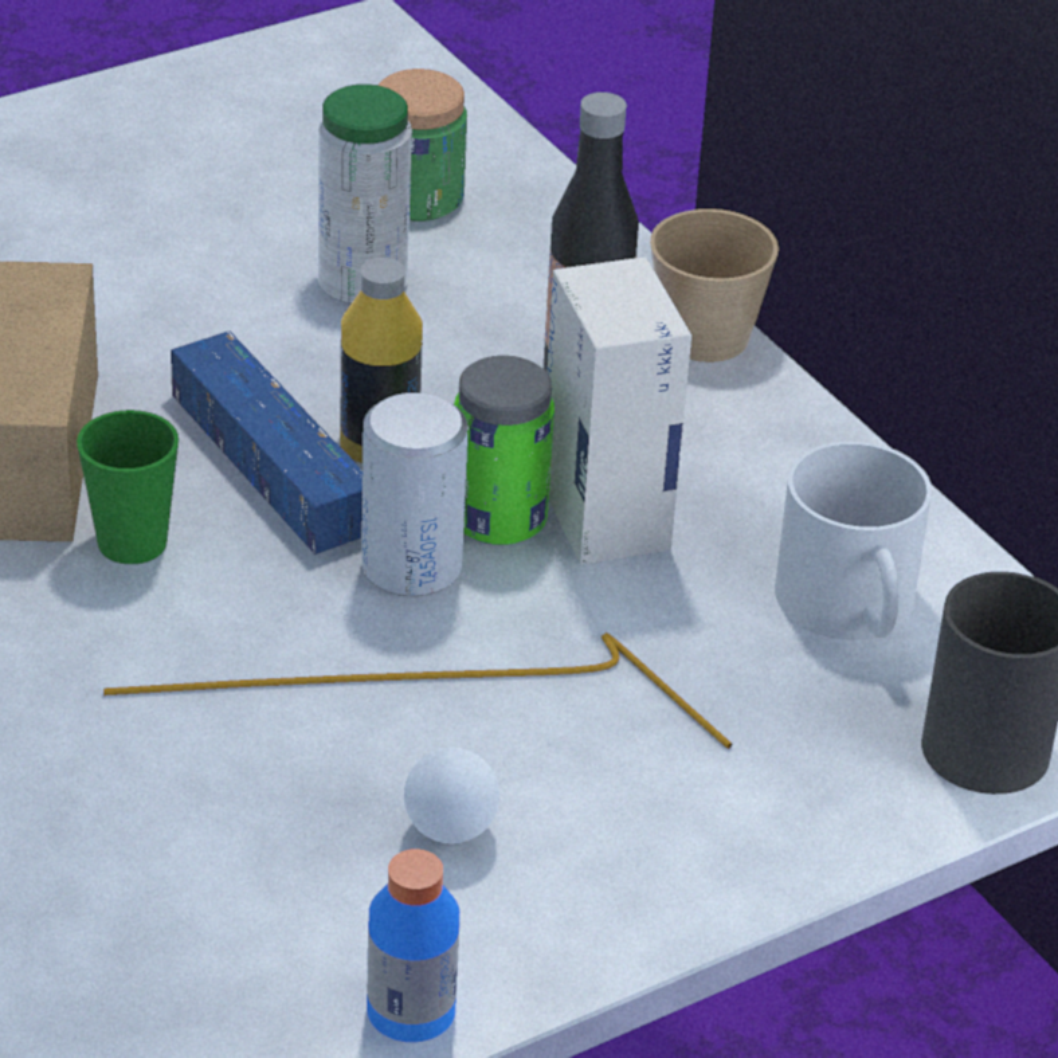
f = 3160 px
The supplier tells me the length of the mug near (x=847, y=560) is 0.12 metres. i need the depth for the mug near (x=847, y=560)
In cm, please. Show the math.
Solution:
Real span ≈ 12.0 cm (from the question)
Opposite edges: (837, 638), (865, 443)
Apparent span = sqrt((865 - 837)^2 + (638 - 443)^2) = 197 px
Distance = focal length * real span / apparent span = 3160 * 12.0 / 197 = 192.5 cm
